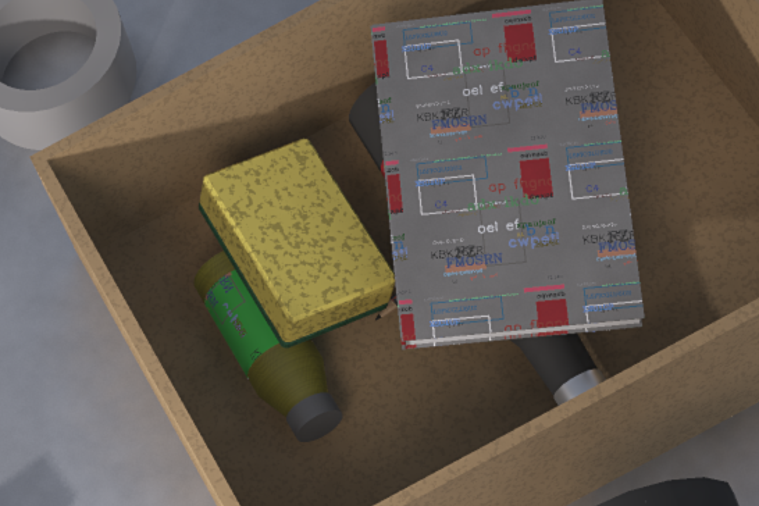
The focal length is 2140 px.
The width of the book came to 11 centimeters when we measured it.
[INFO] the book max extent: 16.4 centimeters
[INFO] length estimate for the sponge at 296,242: 9.7 centimeters
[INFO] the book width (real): 11 centimeters
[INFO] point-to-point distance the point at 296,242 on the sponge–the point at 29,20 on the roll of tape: 24.1 centimeters
